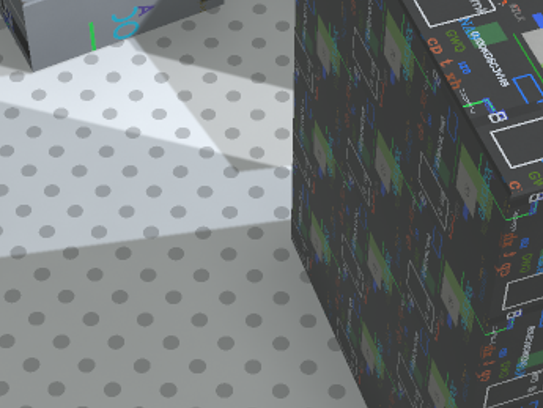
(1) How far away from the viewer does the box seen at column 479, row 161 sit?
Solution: ~0.417 m.
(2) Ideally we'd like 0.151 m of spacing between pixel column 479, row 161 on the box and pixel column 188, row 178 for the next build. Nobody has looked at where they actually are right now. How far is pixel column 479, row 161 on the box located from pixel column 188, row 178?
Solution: ~0.265 m.
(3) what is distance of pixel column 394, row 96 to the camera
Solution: ~0.47 m.
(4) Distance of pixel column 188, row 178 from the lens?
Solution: ~0.668 m.
